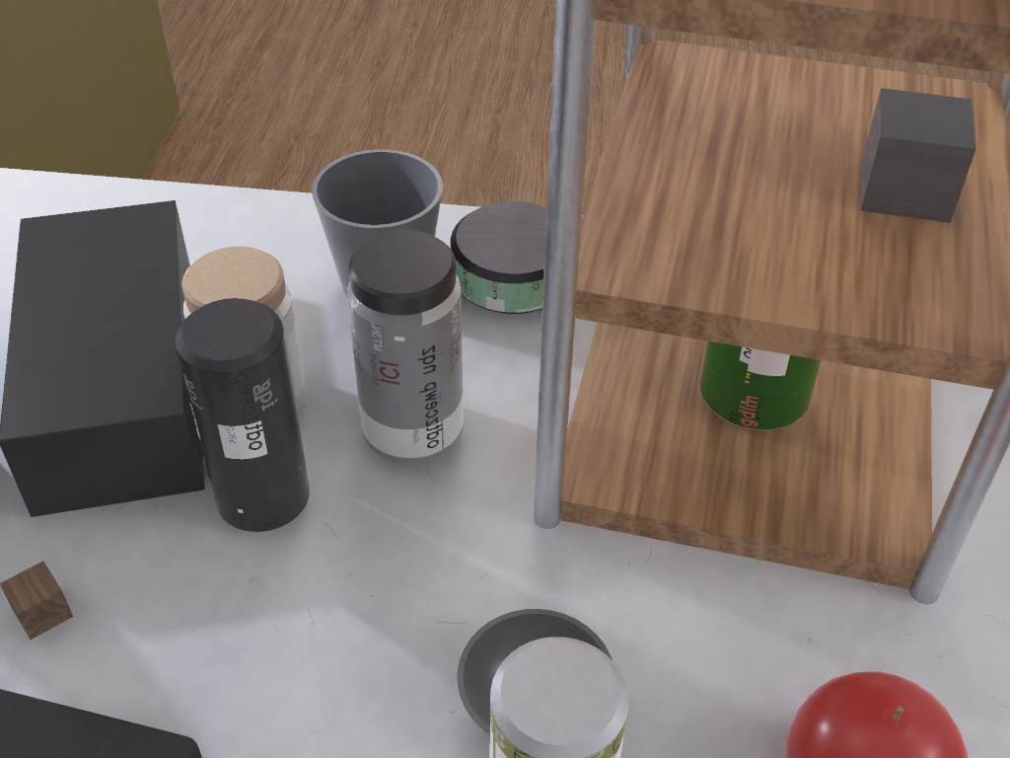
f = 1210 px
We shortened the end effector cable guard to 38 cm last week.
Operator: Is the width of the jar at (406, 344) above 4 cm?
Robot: yes
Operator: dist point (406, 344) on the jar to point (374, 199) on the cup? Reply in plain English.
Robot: Between point (406, 344) on the jar and point (374, 199) on the cup, the distance is 21.1 cm.
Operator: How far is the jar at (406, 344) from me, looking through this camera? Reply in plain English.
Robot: The scene depth at the jar at (406, 344) is 64 cm.
